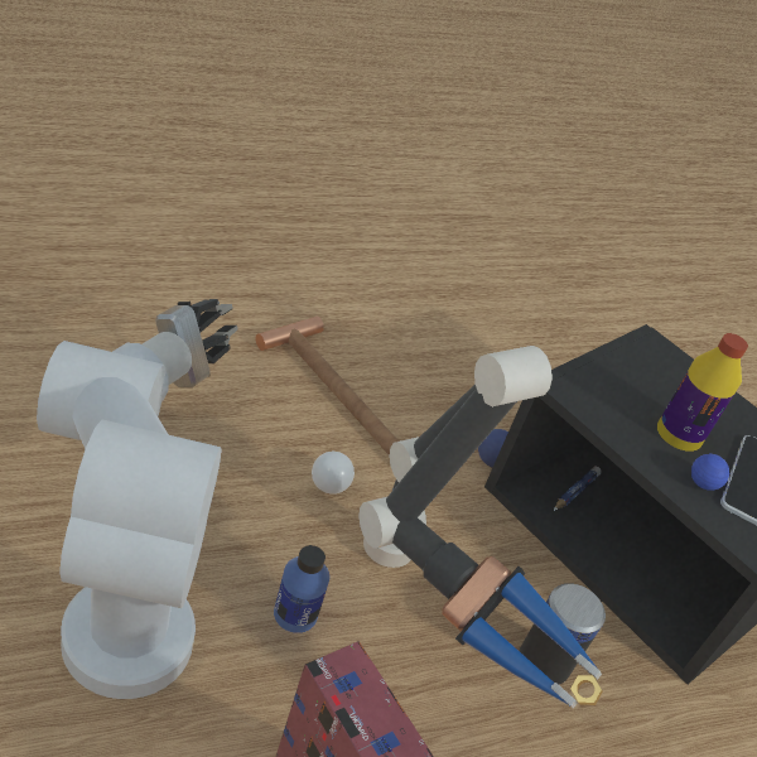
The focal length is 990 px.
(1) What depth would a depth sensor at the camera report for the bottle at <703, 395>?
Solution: 116.4 cm.
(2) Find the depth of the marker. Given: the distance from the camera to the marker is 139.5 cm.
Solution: 139.5 cm.
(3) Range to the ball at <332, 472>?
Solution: 129.1 cm.
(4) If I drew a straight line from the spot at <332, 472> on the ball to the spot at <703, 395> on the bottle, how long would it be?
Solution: 46.9 cm.
